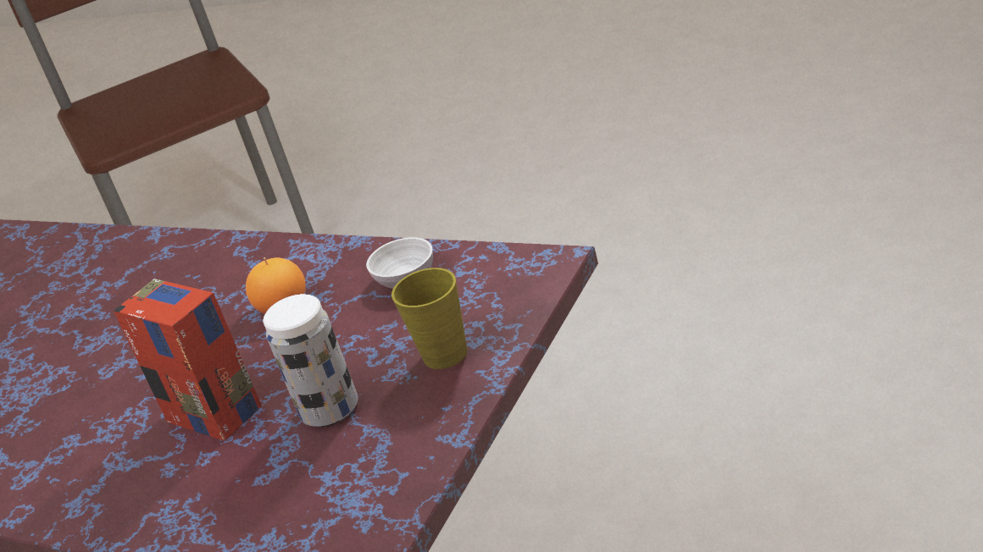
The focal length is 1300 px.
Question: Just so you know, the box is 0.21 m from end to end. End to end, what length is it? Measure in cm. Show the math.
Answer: Real span = 21.0 cm, as given
There's nothing to calculate: the length is 21.0 cm.
